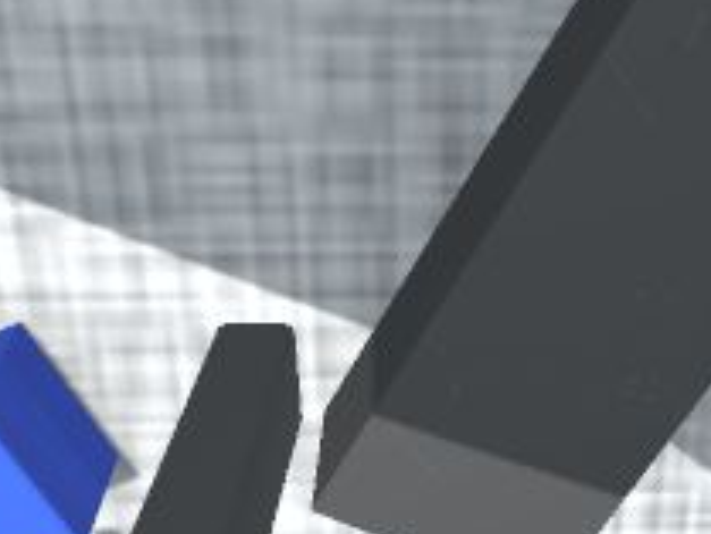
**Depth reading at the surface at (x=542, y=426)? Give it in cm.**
24.3

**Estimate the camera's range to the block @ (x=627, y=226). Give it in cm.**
21.9

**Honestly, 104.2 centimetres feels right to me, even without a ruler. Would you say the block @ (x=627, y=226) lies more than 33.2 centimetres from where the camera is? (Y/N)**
N

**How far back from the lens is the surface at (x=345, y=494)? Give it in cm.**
25.4

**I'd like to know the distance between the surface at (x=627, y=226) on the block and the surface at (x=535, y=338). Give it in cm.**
2.9

